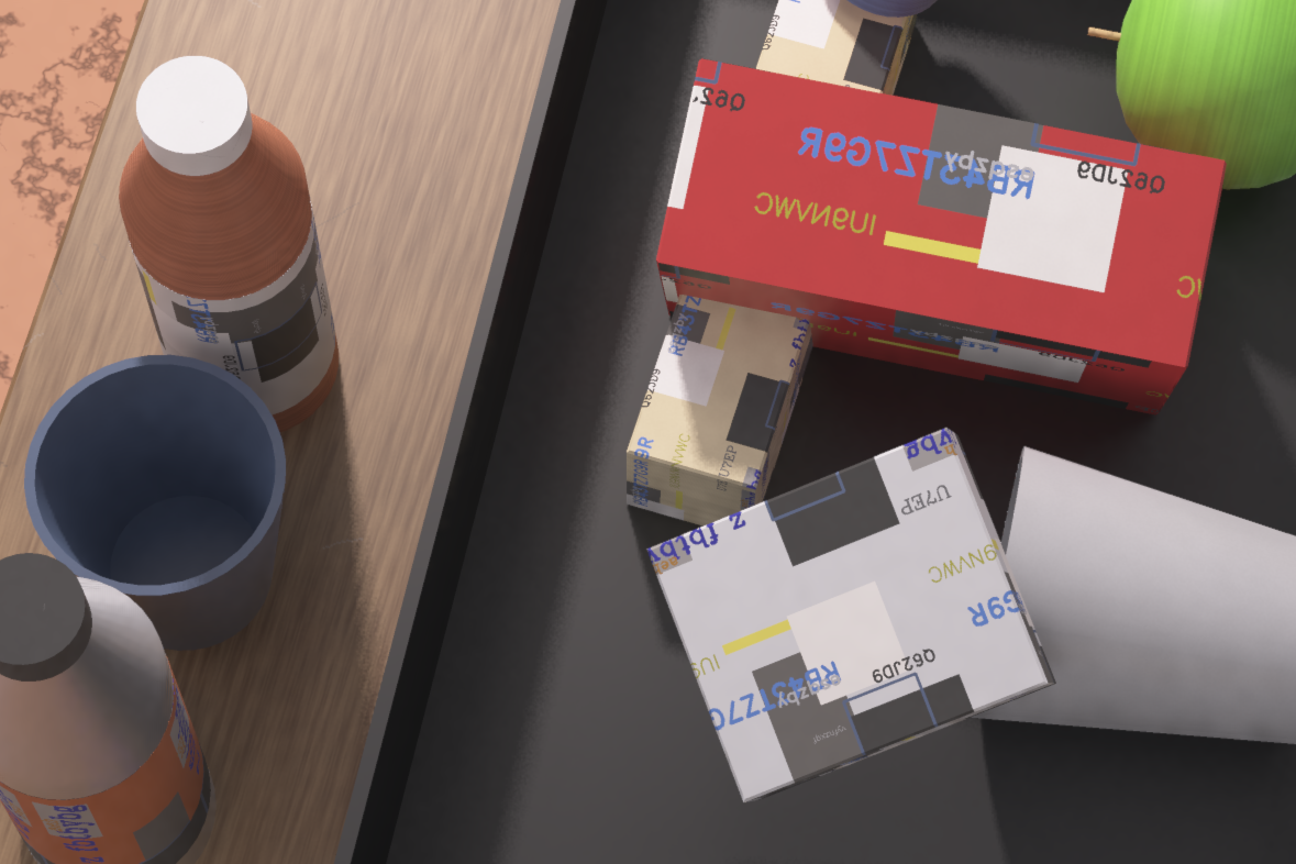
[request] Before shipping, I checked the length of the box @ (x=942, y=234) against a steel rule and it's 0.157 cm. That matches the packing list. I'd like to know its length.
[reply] 0.157 cm can't be right. It looks like about 0.157 metres.
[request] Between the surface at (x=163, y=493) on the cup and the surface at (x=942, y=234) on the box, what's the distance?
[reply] Somewhere around 0.254 metres.
